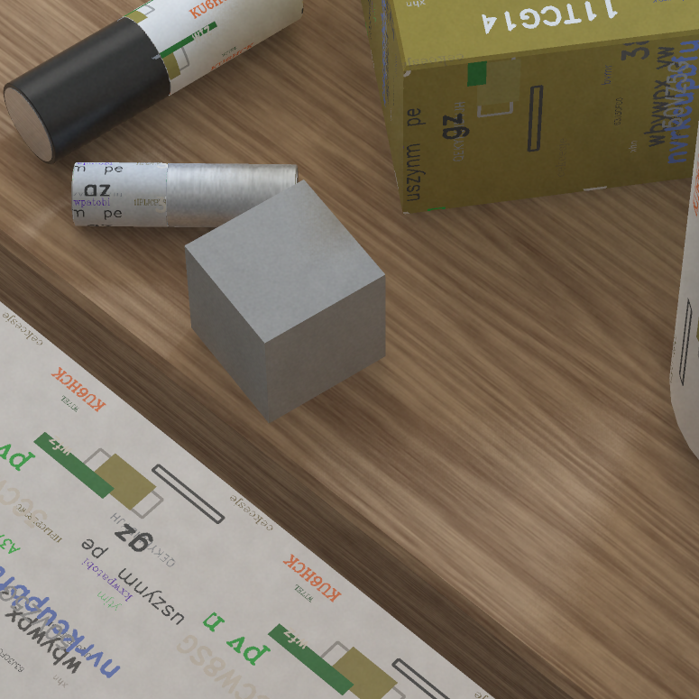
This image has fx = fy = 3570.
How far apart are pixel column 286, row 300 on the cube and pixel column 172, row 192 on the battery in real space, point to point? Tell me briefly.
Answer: Roughly 0.052 m.
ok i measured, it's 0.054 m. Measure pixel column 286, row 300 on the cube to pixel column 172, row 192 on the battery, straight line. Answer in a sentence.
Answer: It comes to 0.054 m.
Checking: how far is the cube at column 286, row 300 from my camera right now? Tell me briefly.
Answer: Depth: 0.777 m.
